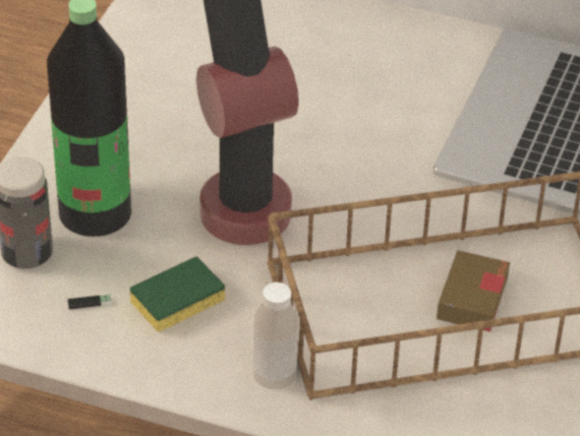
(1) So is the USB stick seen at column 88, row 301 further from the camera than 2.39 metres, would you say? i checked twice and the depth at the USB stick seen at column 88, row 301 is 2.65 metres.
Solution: yes
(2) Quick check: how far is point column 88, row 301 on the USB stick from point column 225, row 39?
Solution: 0.41 metres
